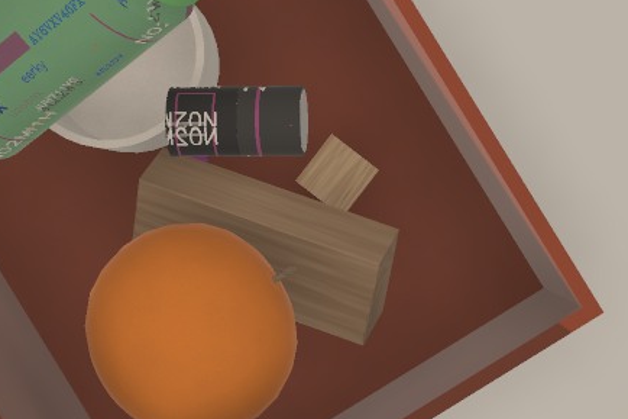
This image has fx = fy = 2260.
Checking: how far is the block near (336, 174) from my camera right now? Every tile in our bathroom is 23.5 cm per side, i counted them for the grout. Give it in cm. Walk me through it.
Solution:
Physical span ≈ 2.3 cm
Endpoints: (314, 158), (359, 192)
Apparent span = √((359 − 314)² + (192 − 158)²) = 56 px
Depth = focal length × physical span ÷ apparent span = 2260 × 2.3 ÷ 56 = 92.8 cm
